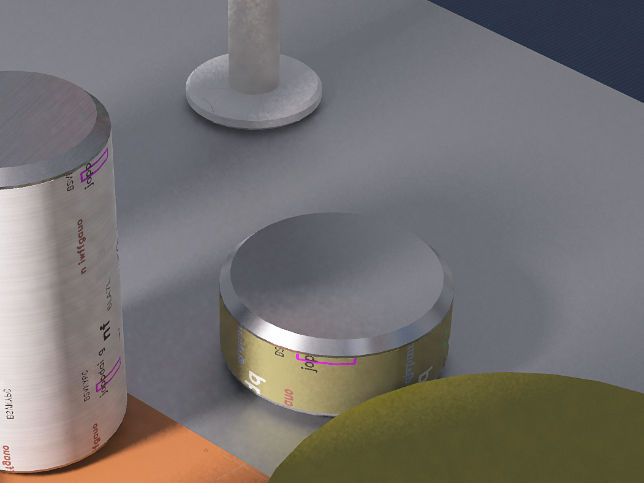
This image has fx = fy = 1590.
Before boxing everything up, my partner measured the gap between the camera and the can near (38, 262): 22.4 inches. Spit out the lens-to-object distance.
The answer is 22.4 inches.
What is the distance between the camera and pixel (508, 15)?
The depth is 130.2 inches.
